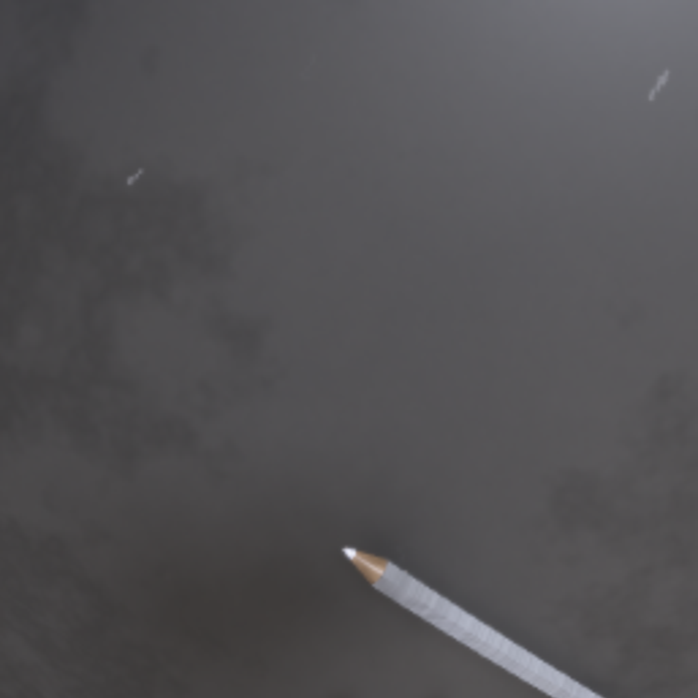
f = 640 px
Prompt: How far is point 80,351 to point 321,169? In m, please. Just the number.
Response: 0.06

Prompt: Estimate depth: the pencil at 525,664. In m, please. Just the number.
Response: 0.125

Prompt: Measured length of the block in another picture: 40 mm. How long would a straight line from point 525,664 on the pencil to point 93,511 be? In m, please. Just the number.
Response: 0.105

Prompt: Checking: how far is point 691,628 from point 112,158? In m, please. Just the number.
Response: 0.159

